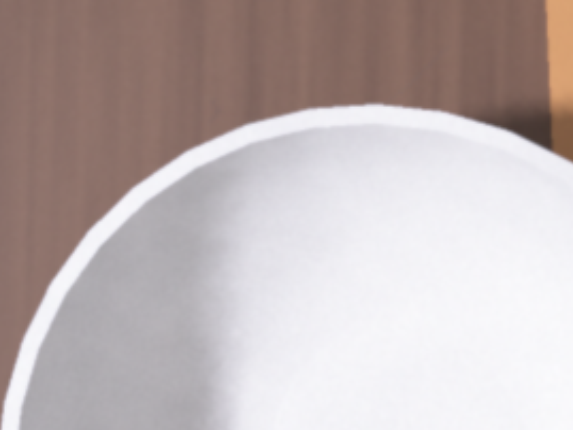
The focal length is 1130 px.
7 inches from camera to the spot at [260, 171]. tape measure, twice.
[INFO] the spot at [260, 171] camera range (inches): 7
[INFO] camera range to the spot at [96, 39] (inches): 9
